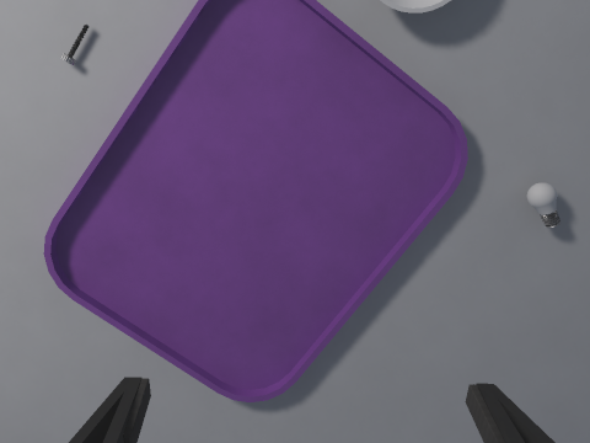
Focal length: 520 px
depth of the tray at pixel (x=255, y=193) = 39.1 cm
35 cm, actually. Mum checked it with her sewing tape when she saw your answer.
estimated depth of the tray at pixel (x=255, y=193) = 35 cm
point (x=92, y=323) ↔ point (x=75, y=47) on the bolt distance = 18.9 cm
